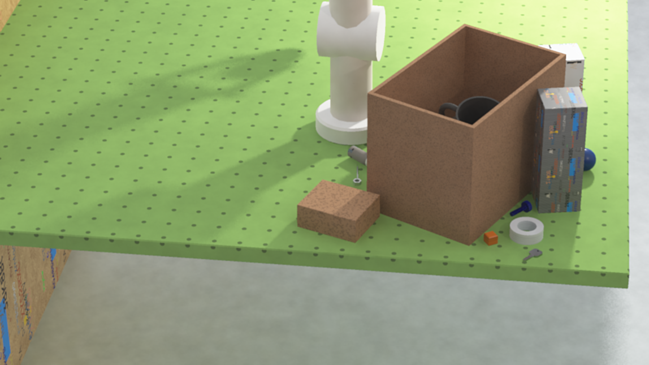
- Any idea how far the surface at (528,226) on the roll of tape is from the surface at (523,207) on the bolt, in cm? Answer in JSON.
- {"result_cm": 5}
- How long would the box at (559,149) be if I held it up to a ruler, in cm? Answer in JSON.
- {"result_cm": 21}
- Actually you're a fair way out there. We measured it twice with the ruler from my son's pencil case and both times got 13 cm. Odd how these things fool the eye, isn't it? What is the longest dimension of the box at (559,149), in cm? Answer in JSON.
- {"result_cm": 13}
